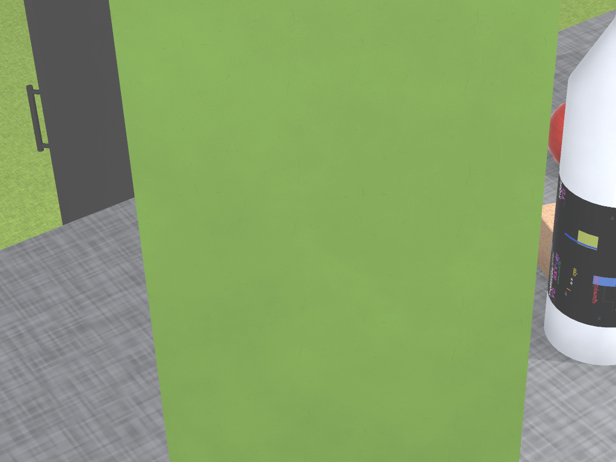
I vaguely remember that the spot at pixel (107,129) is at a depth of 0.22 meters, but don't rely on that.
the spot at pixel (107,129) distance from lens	2.474 meters
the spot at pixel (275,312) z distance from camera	0.73 meters
